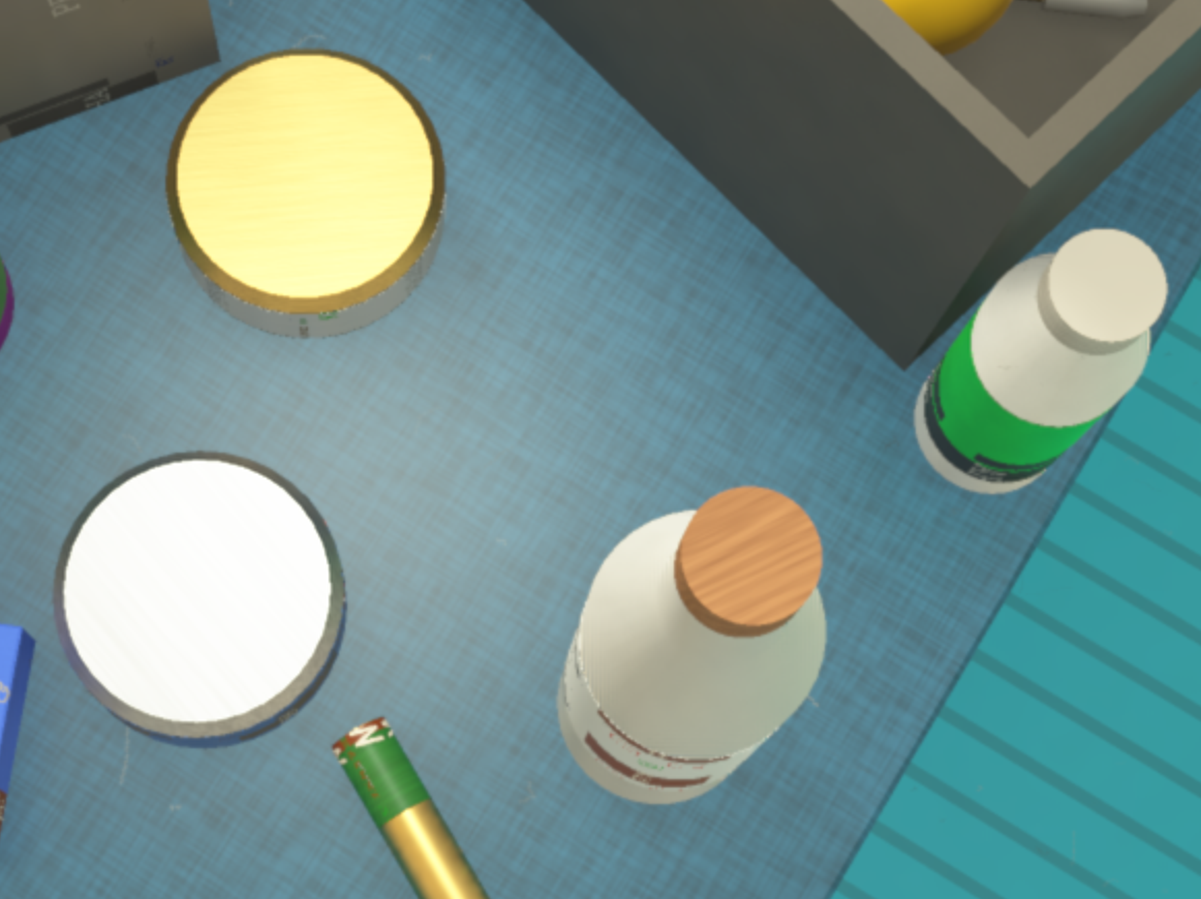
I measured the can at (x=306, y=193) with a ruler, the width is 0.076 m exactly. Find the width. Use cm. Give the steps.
Actual size ≈ 7.6 cm (given)
No estimate is needed, so the answer is 7.6 cm.
